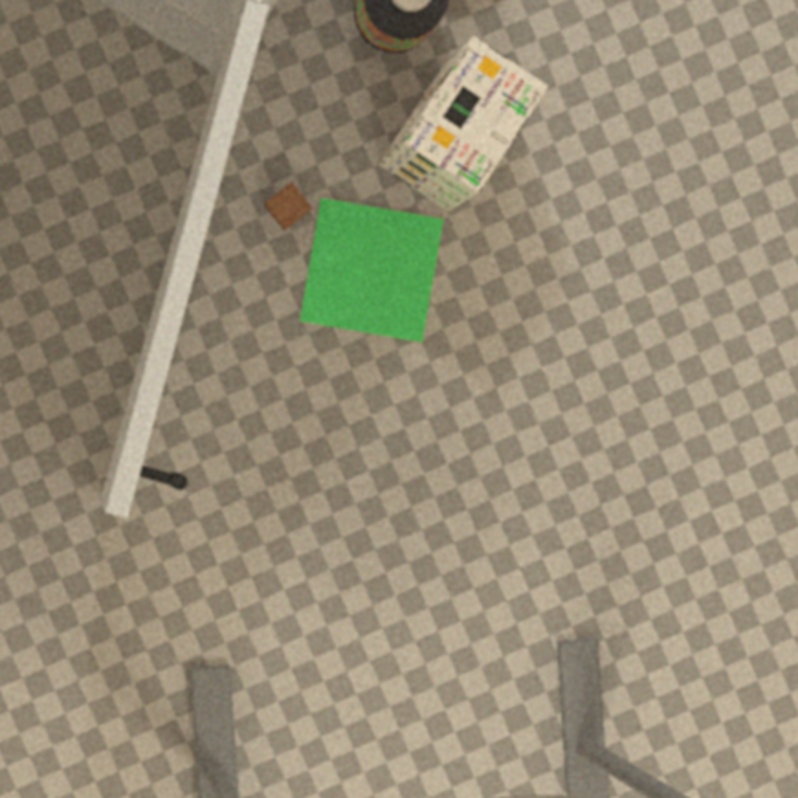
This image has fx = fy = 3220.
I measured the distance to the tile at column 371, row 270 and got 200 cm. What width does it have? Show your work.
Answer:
Distance ≈ 200.0 cm (from the question)
Edge pixels: (310, 259), (431, 280)
Size in pixels = √((431 - 310)² + (280 - 259)²) = 123 px
Actual size = distance × size in pixels / focal length = 200.0 × 123 / 3220 = 7.6 cm
